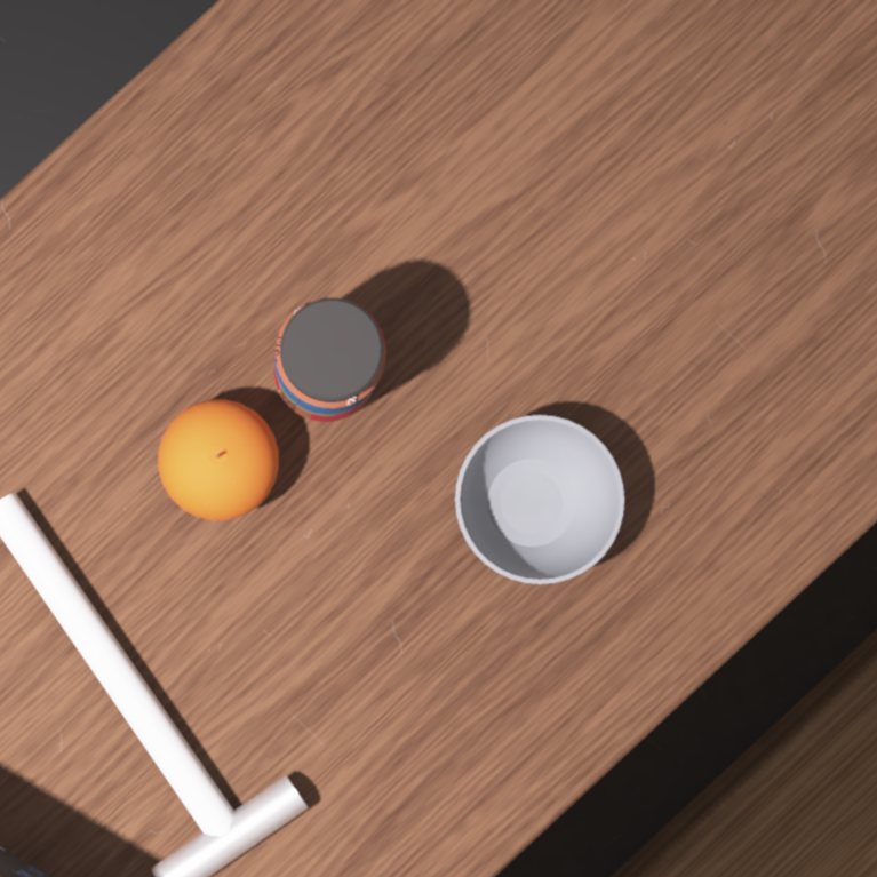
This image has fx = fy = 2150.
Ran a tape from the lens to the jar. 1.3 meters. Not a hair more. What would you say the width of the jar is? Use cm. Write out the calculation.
Depth ≈ 130.0 cm, as given
Opposite edges: (274, 359), (385, 359)
Apparent span = 385 − 274 = 111 px
True span = depth × apparent span / focal length = 130.0 × 111 / 2150 = 6.7 cm
